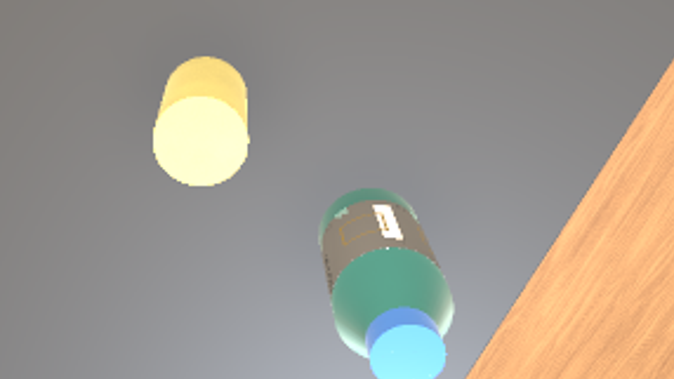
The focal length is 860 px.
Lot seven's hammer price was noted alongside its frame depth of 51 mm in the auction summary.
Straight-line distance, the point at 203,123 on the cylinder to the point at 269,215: 101 mm.
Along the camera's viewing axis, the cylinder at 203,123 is 352 mm out.
